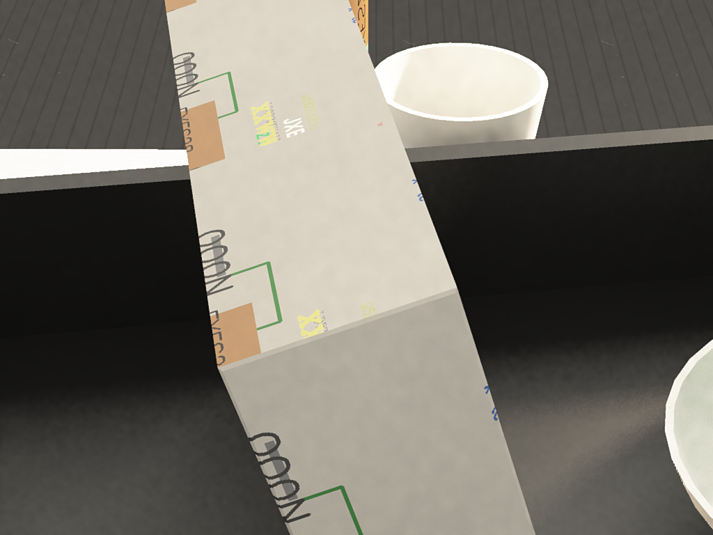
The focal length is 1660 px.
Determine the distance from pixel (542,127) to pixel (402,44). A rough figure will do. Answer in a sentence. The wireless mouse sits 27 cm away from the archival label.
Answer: The Euclidean distance from pixel (542,127) to pixel (402,44) measures 38 cm.
